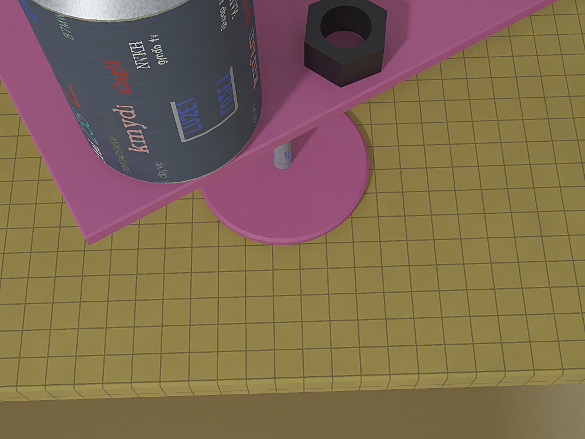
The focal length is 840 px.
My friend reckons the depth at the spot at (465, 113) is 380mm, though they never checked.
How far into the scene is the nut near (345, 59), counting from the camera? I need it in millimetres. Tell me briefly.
The nut near (345, 59) sits about 332mm away.
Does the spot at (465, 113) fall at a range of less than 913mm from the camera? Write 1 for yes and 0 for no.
1
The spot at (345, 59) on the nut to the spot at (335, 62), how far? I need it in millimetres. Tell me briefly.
Approximately 4mm.
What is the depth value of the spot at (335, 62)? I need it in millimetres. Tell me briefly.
Approximately 333mm.
